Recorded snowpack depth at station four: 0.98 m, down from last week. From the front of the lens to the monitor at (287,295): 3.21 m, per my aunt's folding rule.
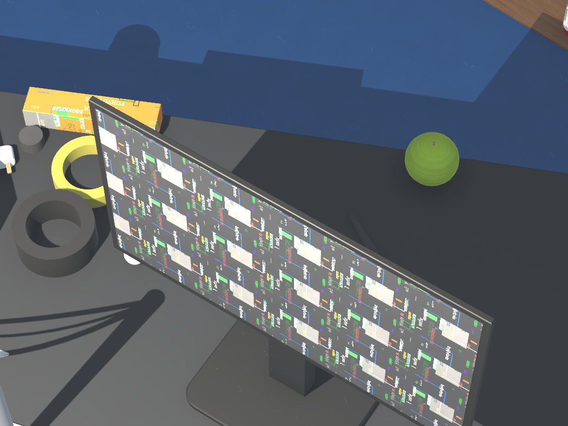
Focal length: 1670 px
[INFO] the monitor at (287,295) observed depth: 3.21 m
